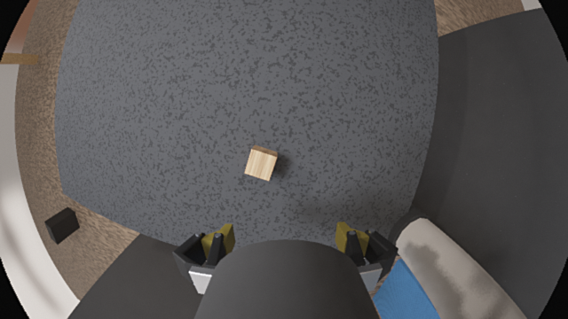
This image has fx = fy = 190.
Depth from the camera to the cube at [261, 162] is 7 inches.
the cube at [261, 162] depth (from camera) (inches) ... 7
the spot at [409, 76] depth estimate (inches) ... 7
